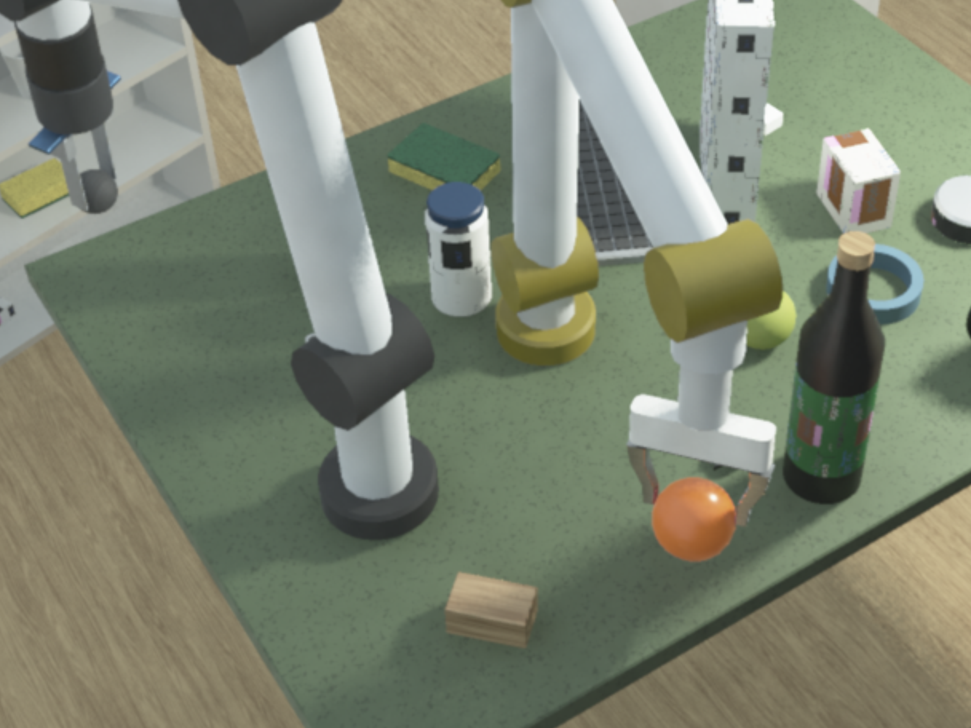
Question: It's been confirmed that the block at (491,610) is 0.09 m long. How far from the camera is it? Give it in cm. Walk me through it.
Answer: True size ≈ 9.0 cm (as stated)
Edge pixels: (447, 601), (533, 618)
Size in pixels = sqrt((533 - 447)^2 + (618 - 601)^2) = 88 px
Focal length ≈ 1700 px
Depth = focal length * true size / size in pixels = 1700 * 9.0 / 88 = 173.9 cm
